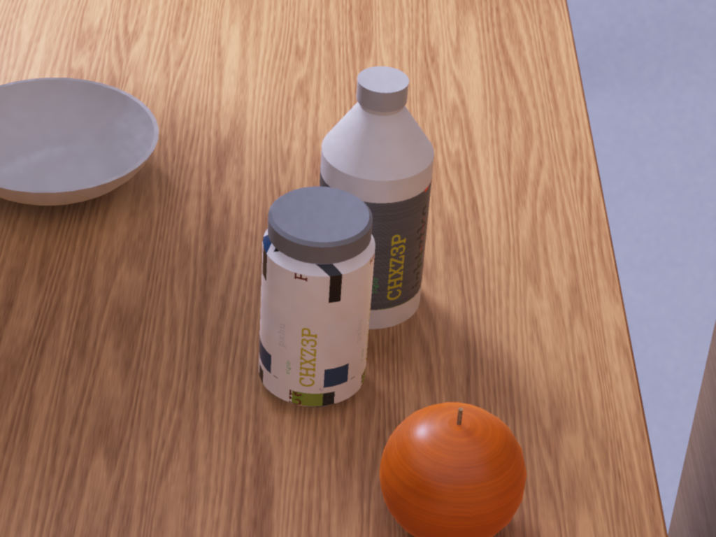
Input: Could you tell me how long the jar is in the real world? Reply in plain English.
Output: The overall length of the jar works out to 12.8 centimetres.
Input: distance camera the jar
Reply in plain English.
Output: The camera is separated from the jar by 99.4 centimetres.
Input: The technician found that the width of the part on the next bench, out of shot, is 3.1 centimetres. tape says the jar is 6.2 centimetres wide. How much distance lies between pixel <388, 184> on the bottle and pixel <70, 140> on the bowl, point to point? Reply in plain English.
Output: The direct distance between pixel <388, 184> on the bottle and pixel <70, 140> on the bowl works out to 30.7 centimetres.
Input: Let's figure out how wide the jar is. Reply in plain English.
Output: The jar measures 6.2 centimetres across.
